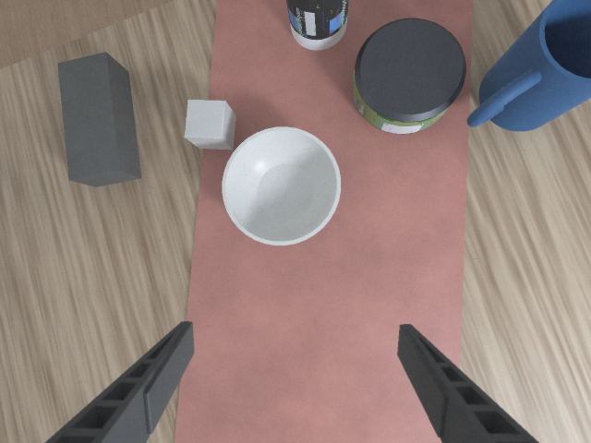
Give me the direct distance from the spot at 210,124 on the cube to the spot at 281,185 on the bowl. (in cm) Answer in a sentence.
The 3D distance between the spot at 210,124 on the cube and the spot at 281,185 on the bowl comes to 7.8cm.

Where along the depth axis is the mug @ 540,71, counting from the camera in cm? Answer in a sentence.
Seen from the camera, the mug @ 540,71 lies at a depth of 20.3cm.

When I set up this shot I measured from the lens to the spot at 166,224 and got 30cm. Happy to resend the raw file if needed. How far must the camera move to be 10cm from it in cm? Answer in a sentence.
That would be 20cm.

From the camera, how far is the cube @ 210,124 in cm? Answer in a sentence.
The distance from the camera to the cube @ 210,124 is 26.7cm.

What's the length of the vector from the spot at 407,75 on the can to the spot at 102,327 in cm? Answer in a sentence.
The distance from the spot at 407,75 on the can to the spot at 102,327 is 34.6cm.

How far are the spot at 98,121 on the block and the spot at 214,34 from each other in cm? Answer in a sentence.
As the crow flies, the spot at 98,121 on the block to the spot at 214,34 is 13.6cm.

